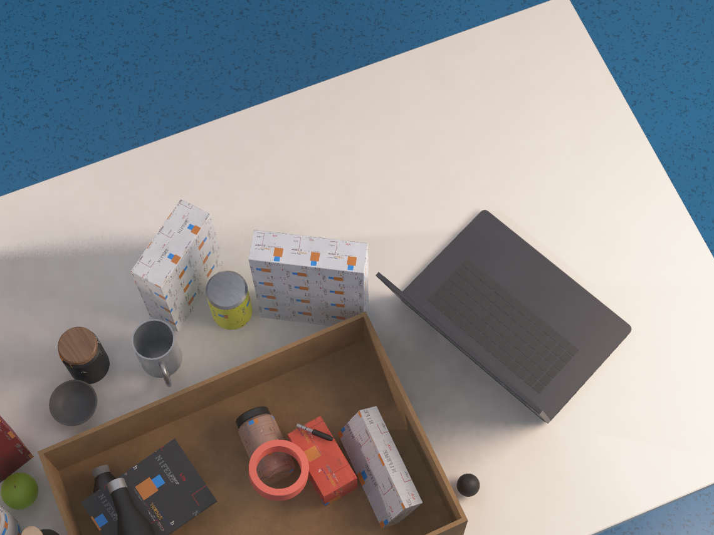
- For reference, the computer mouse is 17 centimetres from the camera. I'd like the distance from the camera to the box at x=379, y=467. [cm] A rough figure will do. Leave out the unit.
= 224
